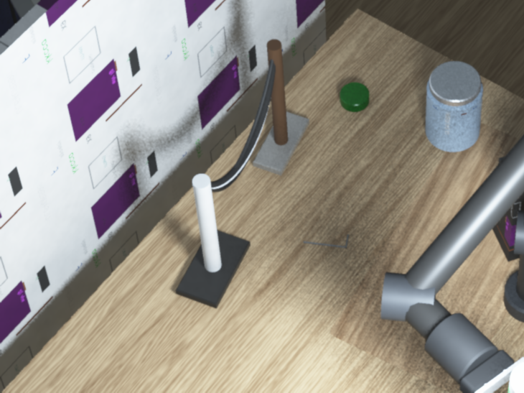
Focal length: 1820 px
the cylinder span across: 0.05 m
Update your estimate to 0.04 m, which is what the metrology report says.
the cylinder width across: 0.04 m
